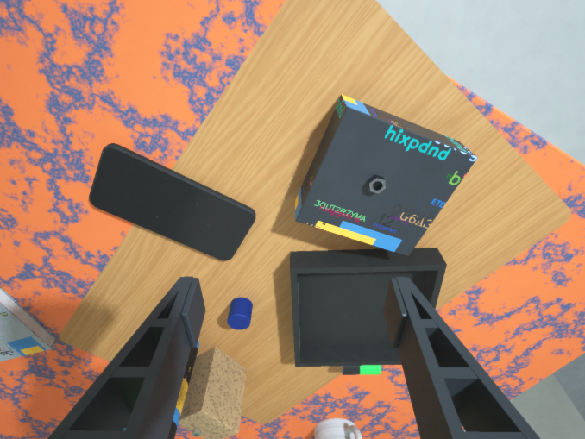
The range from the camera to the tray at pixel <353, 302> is 41.7 centimeters.
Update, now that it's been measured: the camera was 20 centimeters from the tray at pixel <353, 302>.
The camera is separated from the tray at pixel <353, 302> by 20 centimeters.
